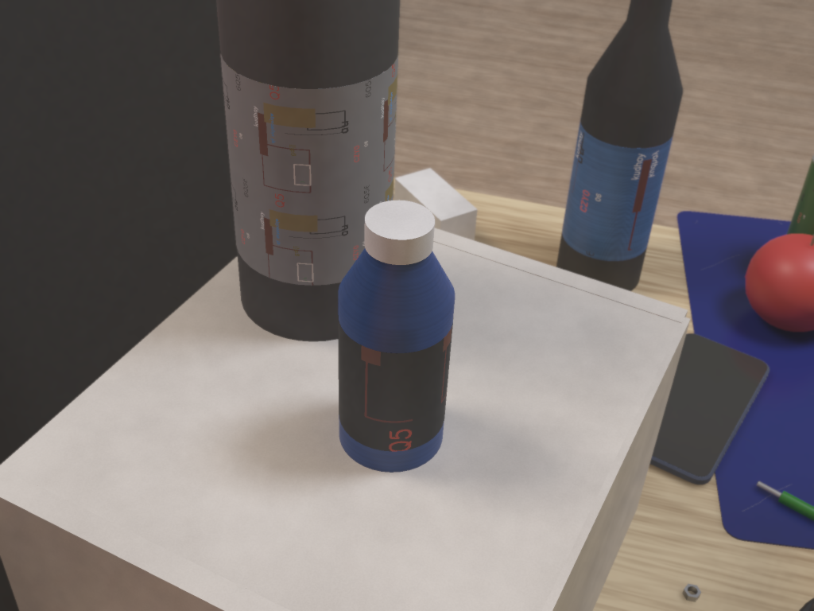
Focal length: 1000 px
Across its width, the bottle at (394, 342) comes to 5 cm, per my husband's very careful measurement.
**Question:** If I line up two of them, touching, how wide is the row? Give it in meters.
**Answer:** 0.1 metres

